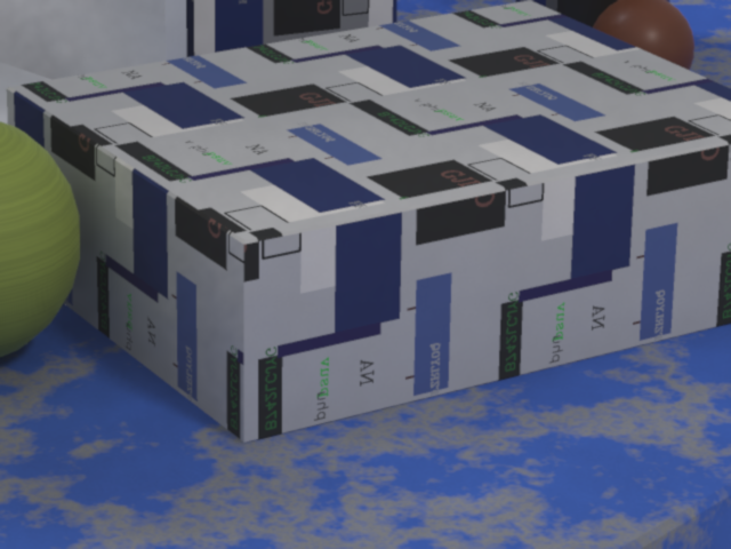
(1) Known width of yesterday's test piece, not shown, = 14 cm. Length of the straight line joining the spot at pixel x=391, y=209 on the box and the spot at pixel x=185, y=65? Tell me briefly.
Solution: 14.2 cm or so.
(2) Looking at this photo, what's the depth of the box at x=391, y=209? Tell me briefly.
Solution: Looks like 76.6 cm.
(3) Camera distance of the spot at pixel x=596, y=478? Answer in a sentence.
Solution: That's 74.9 cm.
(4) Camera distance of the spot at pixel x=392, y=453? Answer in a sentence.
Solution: The depth is 76.1 cm.
